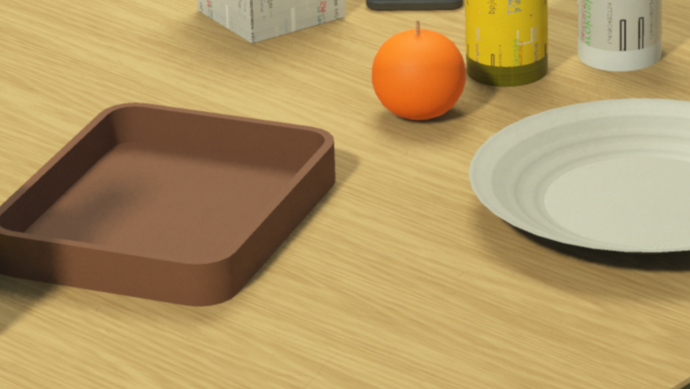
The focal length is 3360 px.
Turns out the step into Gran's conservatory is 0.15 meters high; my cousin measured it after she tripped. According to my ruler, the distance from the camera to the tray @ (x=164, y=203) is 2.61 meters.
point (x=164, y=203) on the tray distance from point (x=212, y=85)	0.23 meters
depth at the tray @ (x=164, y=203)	2.61 meters
